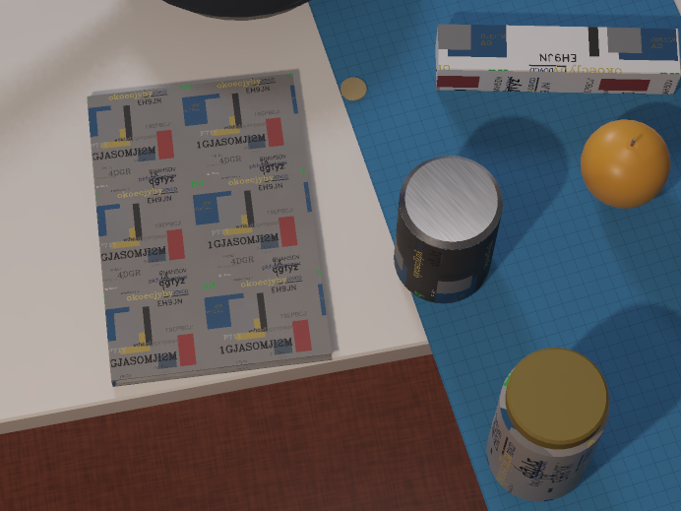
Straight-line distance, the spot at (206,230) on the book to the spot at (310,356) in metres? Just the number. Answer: 0.128
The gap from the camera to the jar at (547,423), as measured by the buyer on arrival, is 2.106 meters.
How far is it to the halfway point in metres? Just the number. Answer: 1.053
